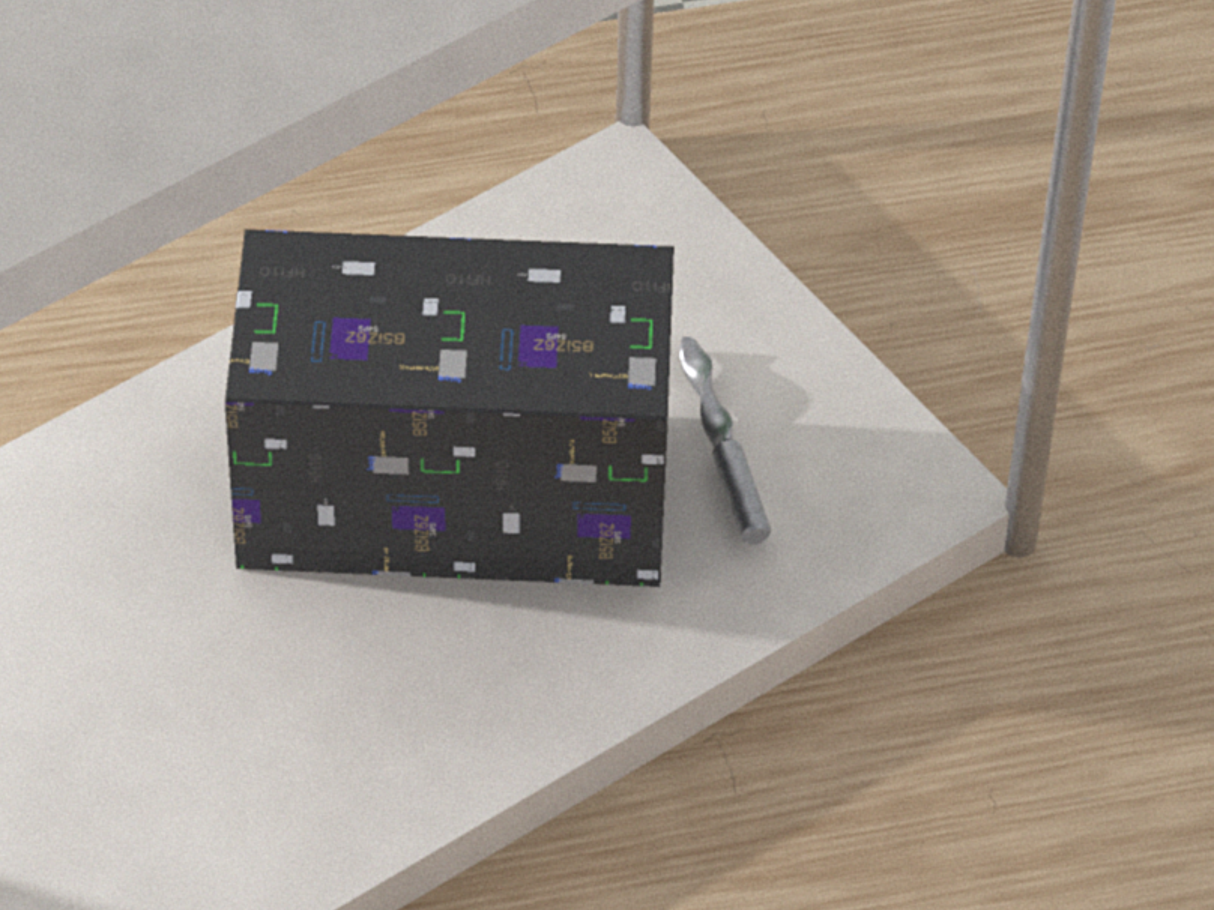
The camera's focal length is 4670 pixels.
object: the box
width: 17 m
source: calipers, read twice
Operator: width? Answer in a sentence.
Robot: Roughly 0.12 m. The 17 m figure must have the wrong number or unit.
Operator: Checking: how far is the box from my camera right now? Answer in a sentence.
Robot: It's about 1.26 m away.
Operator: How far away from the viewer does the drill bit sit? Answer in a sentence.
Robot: The camera is 1.34 m from the drill bit.
